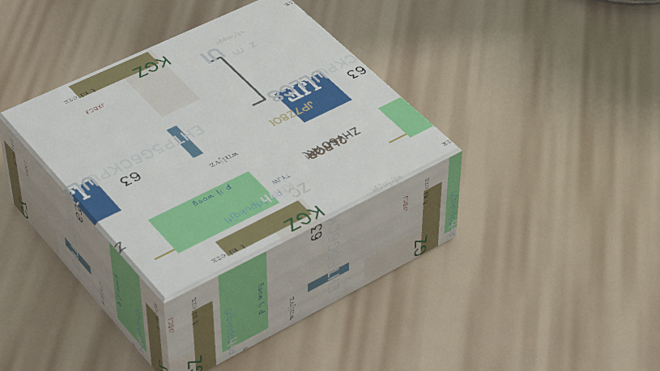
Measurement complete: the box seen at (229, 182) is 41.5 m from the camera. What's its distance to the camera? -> I think there's been a mix-up: it looks like 41.5 cm, not 41.5 m.
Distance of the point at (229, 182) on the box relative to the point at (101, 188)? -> 2.9 cm.
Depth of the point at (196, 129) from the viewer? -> 42.8 cm.
